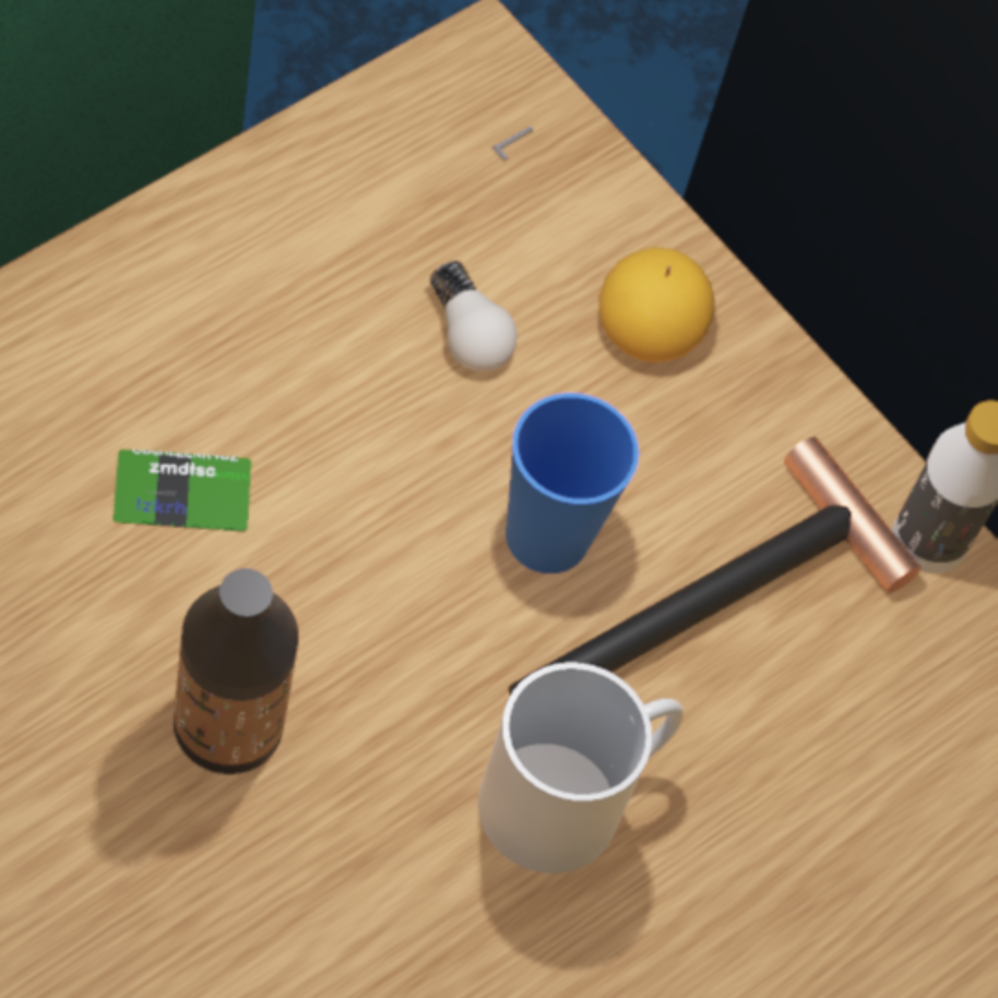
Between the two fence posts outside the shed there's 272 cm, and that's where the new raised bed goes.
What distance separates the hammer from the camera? 187 cm
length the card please 8 cm
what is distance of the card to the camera 190 cm
